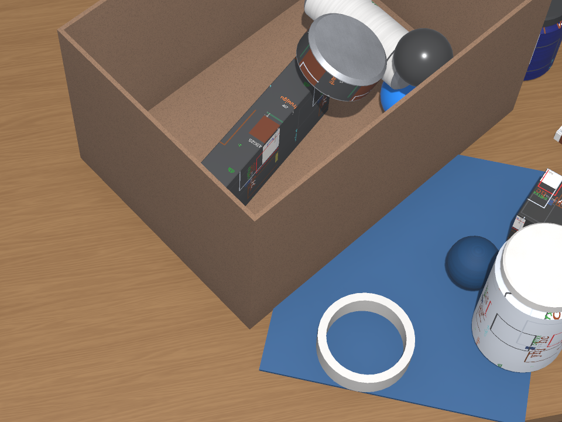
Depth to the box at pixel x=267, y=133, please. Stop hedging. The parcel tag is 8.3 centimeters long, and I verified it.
126.6 centimeters
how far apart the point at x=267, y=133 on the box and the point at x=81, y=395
30.6 centimeters
